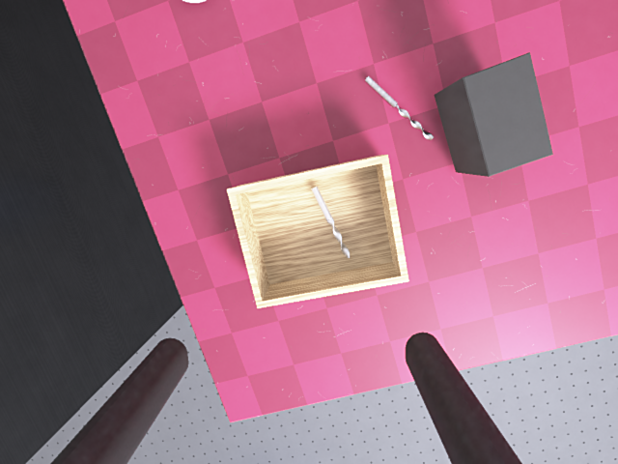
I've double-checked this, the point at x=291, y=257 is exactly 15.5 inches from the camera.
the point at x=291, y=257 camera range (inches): 15.5
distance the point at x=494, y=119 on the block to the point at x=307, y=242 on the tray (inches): 8.3
